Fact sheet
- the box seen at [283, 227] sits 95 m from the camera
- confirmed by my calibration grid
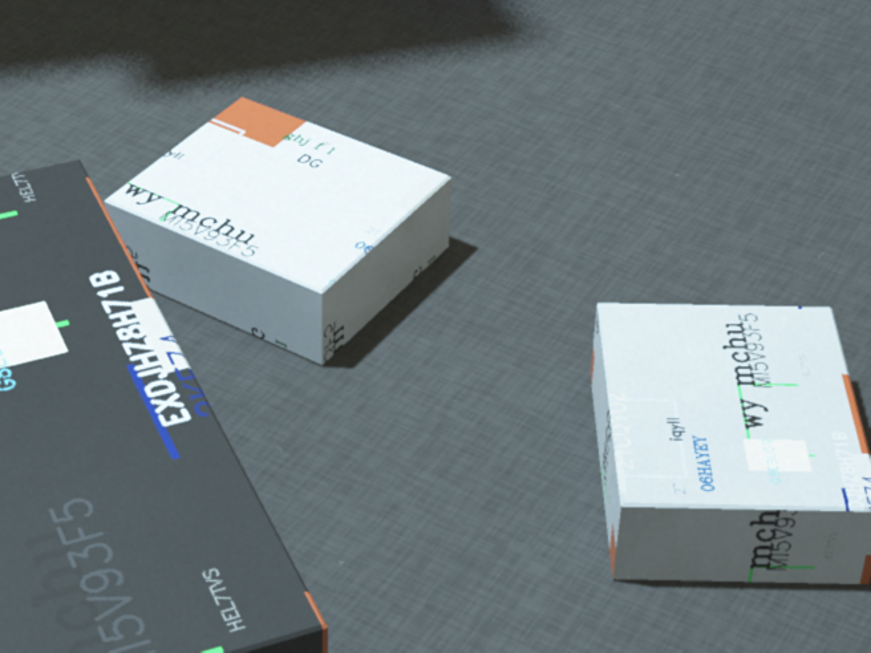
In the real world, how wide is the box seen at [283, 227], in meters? About 0.091 m.
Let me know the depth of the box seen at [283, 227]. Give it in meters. Roughly 0.644 m. The 95 m figure must have the wrong number or unit.
